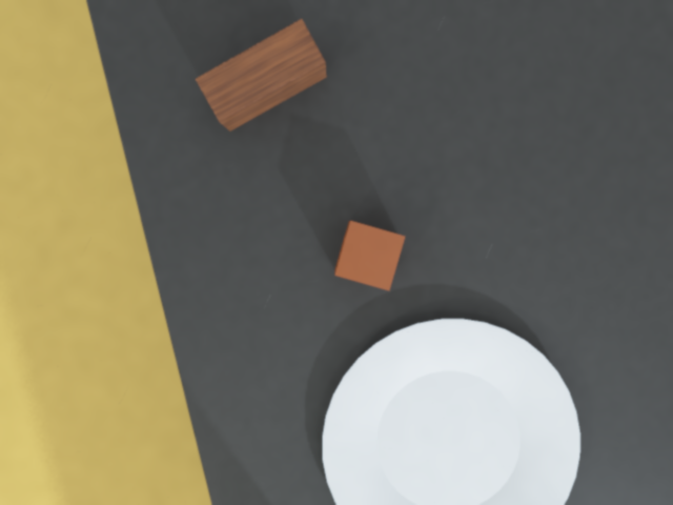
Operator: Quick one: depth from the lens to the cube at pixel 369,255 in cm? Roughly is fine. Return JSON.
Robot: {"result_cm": 39}
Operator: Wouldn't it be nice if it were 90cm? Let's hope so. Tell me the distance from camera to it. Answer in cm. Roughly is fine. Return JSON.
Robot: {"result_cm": 39}
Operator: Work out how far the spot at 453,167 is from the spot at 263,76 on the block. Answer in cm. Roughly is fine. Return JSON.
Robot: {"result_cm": 16}
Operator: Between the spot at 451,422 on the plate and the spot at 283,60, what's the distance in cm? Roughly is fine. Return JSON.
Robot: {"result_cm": 31}
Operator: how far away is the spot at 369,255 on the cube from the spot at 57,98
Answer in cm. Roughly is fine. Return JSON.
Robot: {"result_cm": 101}
